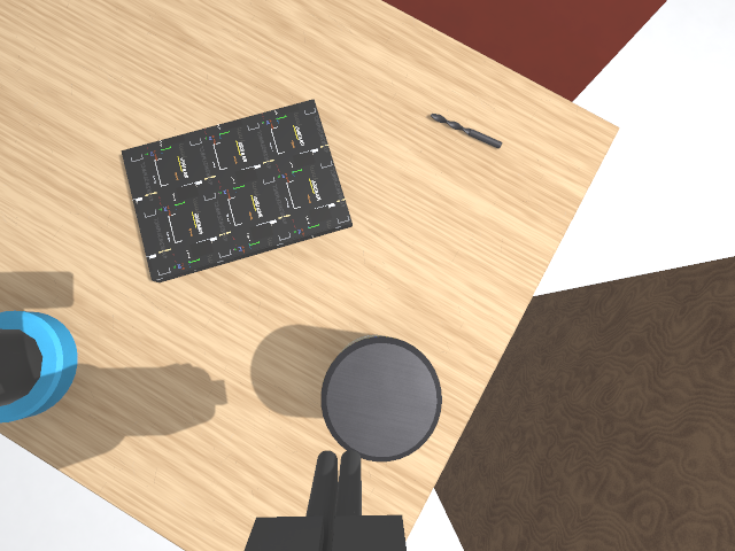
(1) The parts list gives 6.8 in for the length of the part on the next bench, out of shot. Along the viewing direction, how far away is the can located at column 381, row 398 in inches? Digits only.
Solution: 9.3
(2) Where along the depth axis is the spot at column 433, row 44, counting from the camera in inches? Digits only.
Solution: 15.4
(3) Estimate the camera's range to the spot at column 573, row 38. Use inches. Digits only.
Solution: 24.5
